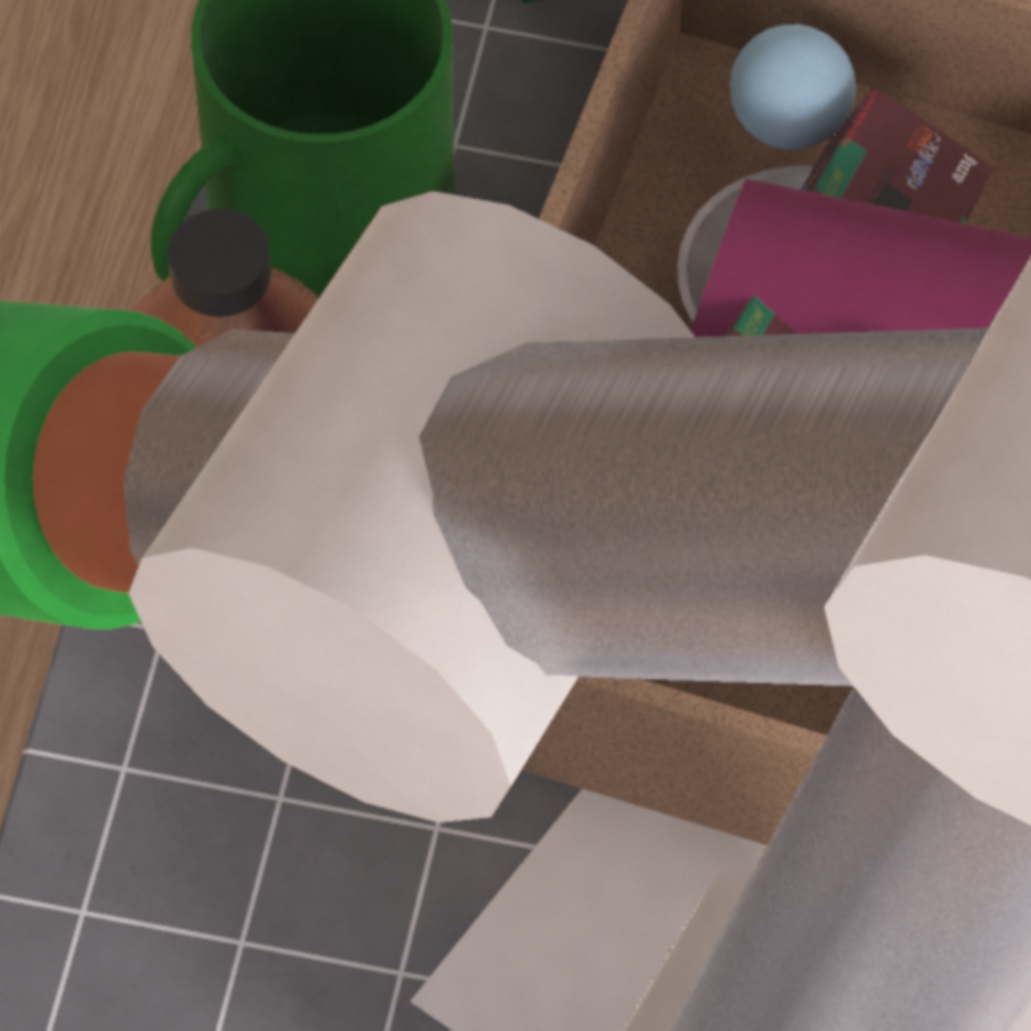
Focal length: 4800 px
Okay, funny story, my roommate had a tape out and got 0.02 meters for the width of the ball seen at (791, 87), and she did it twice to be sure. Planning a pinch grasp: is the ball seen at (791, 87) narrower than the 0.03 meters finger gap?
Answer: yes
